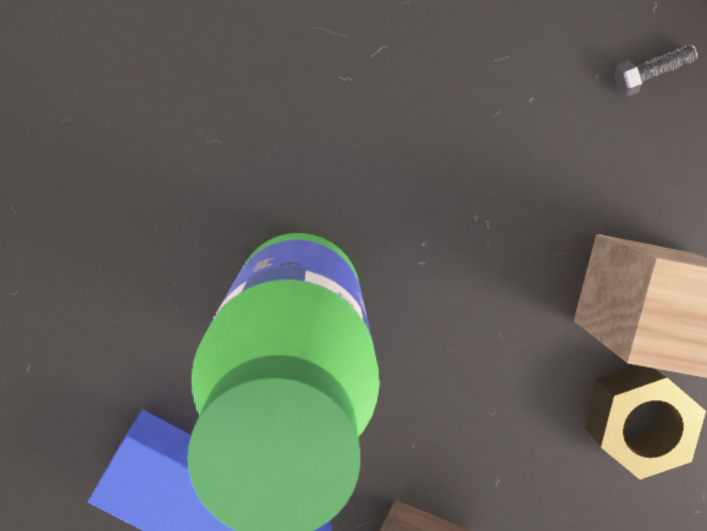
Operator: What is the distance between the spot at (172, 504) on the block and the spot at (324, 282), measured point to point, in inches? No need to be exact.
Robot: 4
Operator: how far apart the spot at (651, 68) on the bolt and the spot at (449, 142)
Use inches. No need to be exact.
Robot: 3
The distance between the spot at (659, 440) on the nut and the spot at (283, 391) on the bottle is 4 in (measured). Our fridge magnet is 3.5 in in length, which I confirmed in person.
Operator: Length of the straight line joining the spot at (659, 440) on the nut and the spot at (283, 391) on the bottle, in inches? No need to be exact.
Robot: 4
